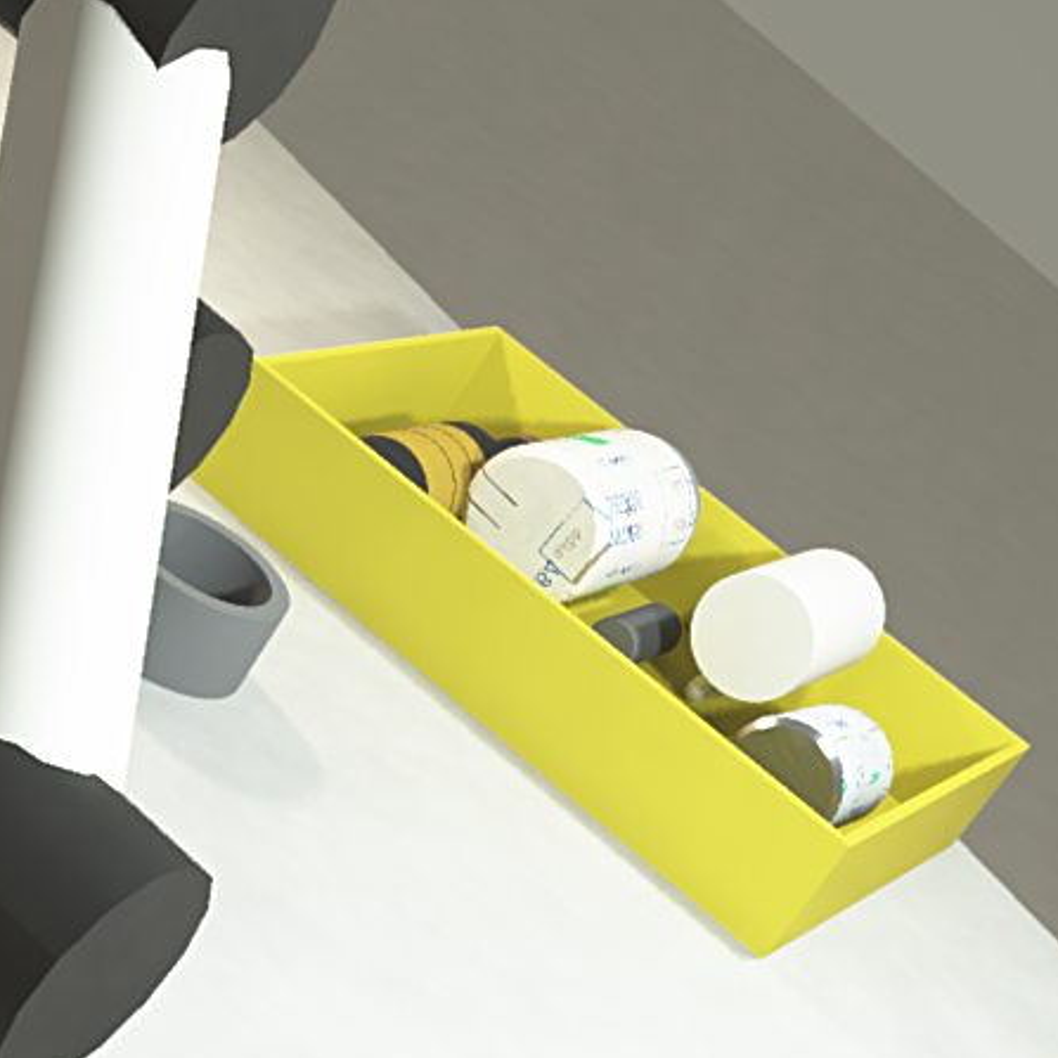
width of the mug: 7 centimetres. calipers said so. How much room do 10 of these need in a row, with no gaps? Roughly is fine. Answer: 70 centimetres
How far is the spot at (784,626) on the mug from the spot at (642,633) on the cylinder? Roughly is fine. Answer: 9 centimetres
